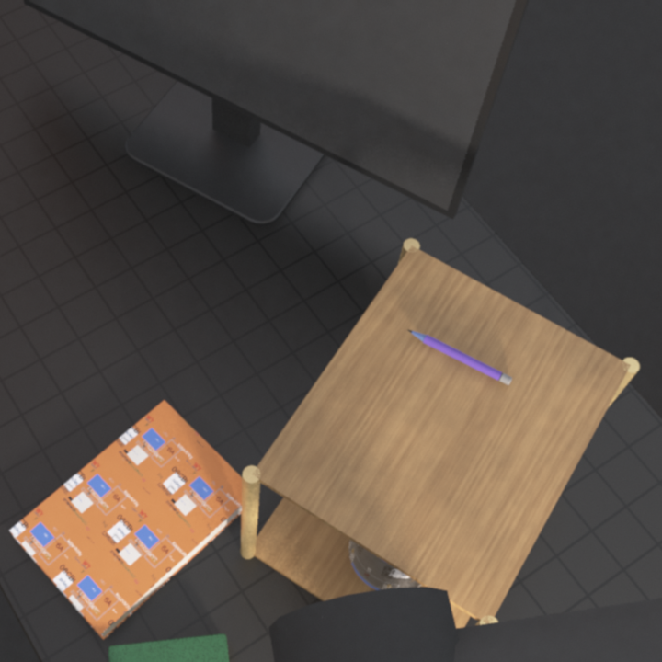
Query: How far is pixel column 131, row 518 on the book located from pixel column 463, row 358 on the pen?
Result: roughly 15 inches
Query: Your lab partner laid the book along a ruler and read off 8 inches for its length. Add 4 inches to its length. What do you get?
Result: 12 inches
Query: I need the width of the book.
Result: roughly 6 inches
